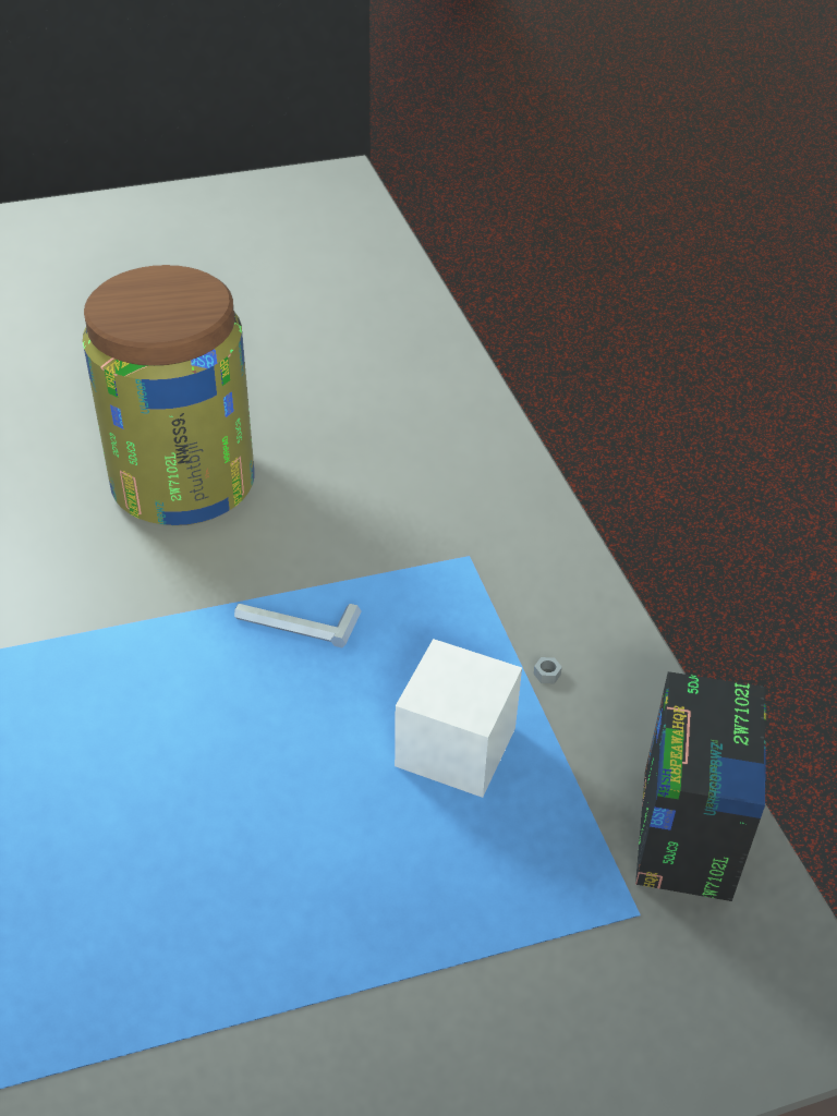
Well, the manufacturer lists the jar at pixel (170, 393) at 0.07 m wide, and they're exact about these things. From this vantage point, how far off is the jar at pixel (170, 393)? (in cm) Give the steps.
Physical size ≈ 7.0 cm (as stated)
Opposite edges: (93, 402), (246, 388)
Size in the image = sqrt((246 - 93)^2 + (402 - 388)^2) = 154 px
Focal length ≈ 1300 px
Depth = focal length * physical size / size in the image = 1300 * 7.0 / 154 = 59.1 cm
